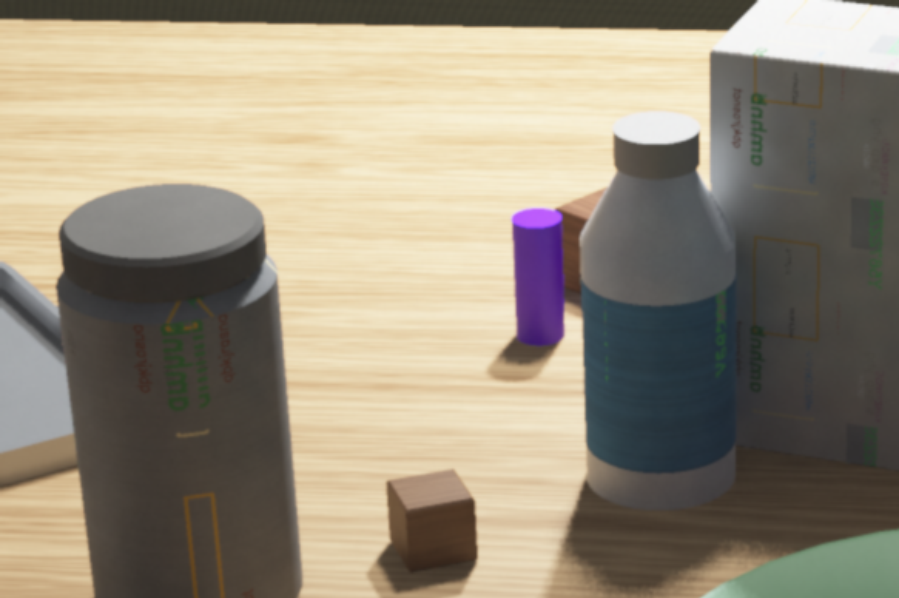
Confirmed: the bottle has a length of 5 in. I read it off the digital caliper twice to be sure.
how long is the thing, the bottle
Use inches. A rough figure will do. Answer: 5
